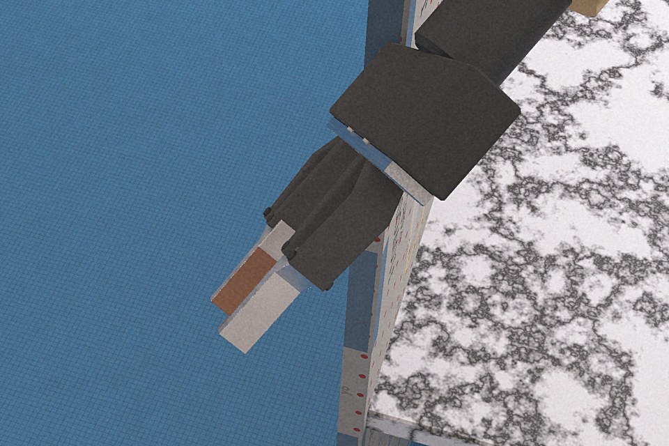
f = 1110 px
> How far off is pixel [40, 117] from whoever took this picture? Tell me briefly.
The camera sees pixel [40, 117] at a depth of 223.3 centimetres.
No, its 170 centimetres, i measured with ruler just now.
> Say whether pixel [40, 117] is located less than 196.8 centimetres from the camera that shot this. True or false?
true
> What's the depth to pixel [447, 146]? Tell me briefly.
The distance from the camera to pixel [447, 146] is 30.9 centimetres.
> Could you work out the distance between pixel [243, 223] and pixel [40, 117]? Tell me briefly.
Between pixel [243, 223] and pixel [40, 117], the distance is 37.8 centimetres.
